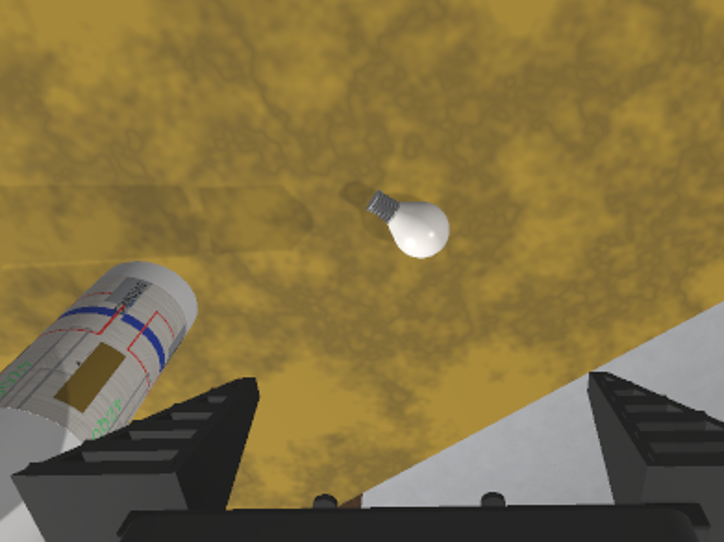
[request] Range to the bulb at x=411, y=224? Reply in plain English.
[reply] Looks like 230 mm.
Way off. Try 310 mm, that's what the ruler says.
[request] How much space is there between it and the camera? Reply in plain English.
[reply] Based on your figure, 310 mm.
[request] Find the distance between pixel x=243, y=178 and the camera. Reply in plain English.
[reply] Depth: 341 mm.
